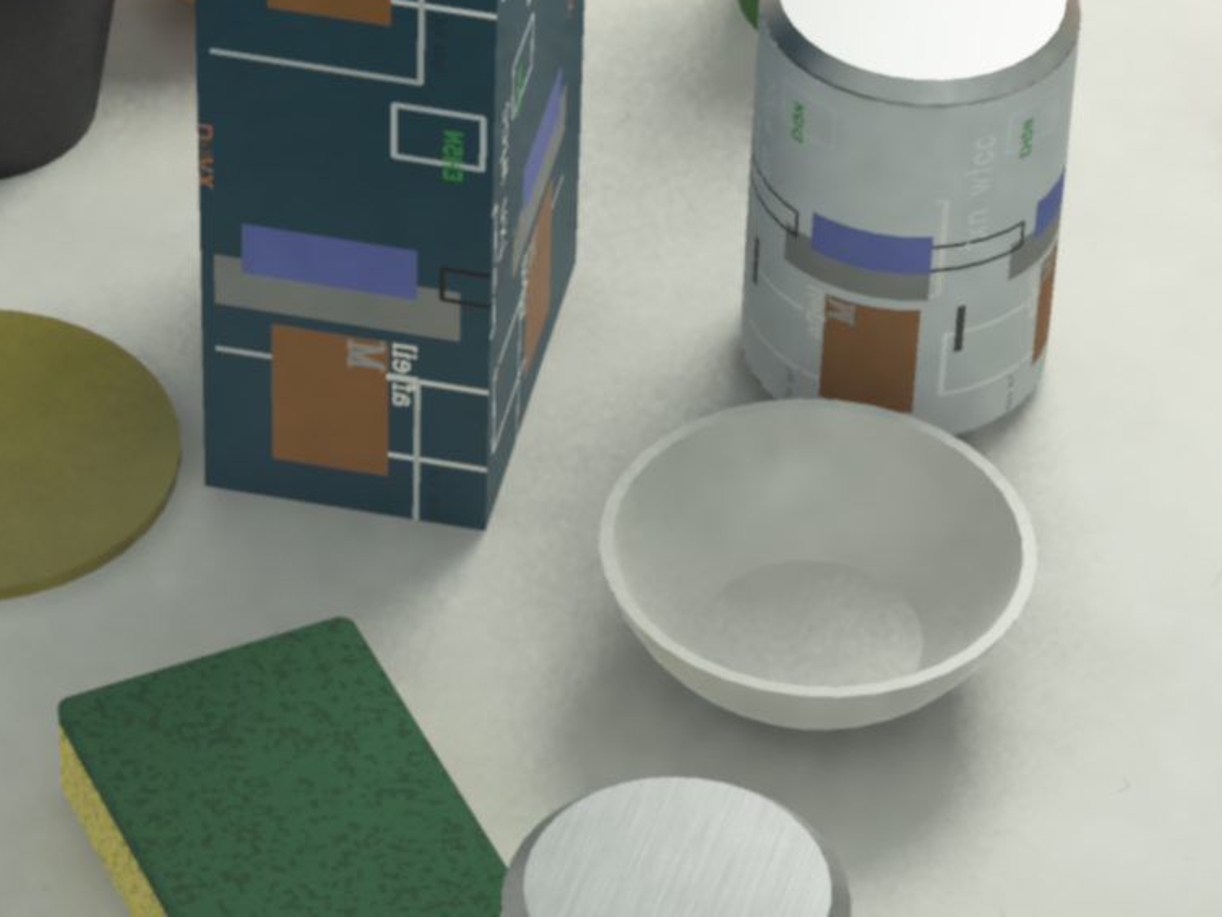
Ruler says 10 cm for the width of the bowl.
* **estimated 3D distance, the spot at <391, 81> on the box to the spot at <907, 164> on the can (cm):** 13
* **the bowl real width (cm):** 10
